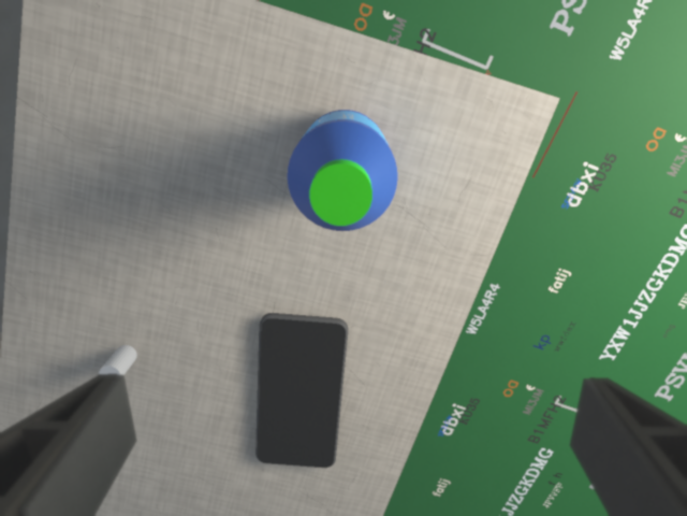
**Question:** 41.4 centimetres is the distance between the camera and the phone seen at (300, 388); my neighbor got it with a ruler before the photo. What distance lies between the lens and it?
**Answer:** 41.4 centimetres

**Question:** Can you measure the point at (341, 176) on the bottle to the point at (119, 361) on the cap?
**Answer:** 26.5 centimetres

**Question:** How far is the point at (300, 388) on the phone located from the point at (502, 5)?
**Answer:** 31.7 centimetres

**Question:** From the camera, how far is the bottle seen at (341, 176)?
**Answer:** 22.9 centimetres

